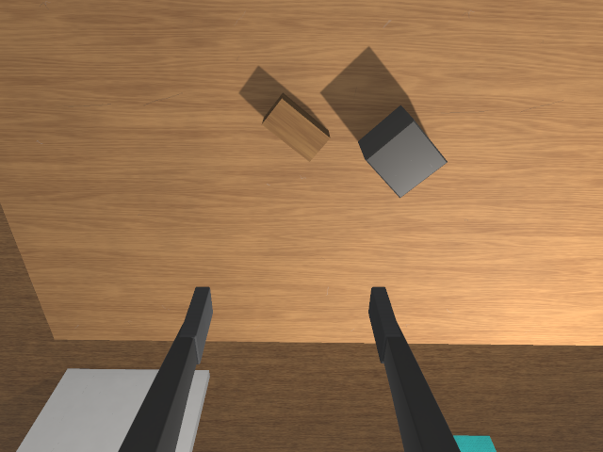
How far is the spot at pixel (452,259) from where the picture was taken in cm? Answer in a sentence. The depth is 52.1 cm.
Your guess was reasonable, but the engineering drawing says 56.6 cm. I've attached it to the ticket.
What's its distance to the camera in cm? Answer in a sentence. You said it's 56.6 cm.
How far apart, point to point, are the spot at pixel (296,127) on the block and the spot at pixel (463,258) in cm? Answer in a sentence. It comes to 30.5 cm.
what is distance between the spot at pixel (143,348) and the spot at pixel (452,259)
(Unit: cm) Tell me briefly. 183.8 cm
